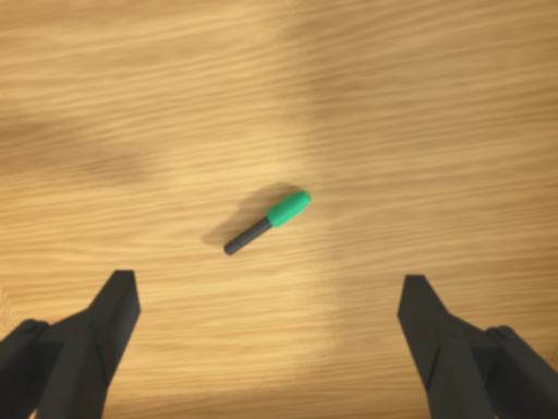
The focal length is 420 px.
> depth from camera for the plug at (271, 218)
197 millimeters
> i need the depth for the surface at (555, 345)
244 millimeters
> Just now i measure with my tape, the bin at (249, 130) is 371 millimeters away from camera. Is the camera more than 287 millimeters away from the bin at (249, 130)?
yes
